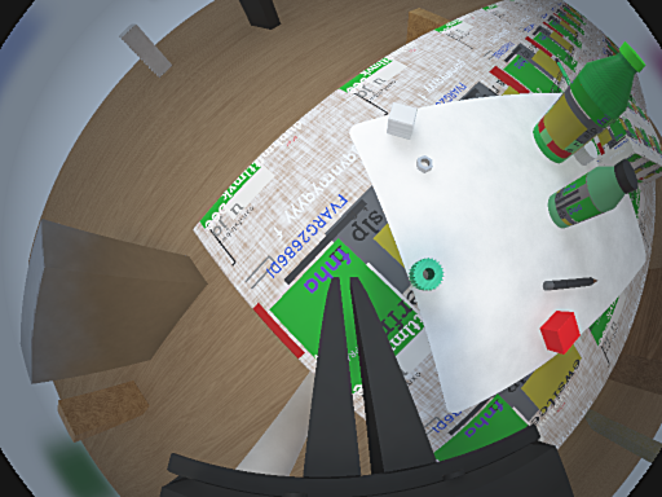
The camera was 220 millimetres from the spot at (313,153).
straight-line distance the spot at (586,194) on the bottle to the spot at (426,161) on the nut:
158 millimetres
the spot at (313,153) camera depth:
220 millimetres
